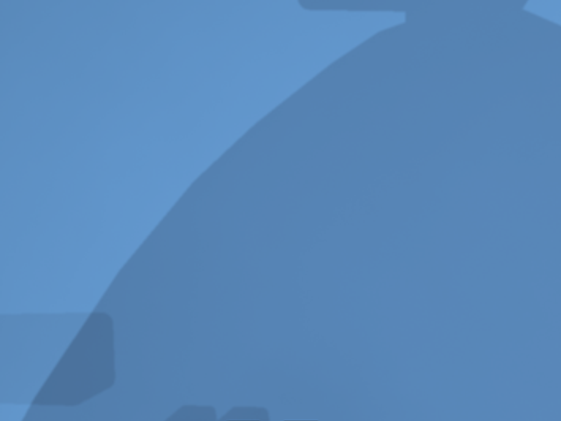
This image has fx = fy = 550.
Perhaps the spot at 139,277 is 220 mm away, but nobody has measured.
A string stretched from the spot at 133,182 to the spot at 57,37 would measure 82 mm.
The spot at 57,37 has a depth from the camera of 238 mm.
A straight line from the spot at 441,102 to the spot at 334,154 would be 38 mm long.
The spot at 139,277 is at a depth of 197 mm.
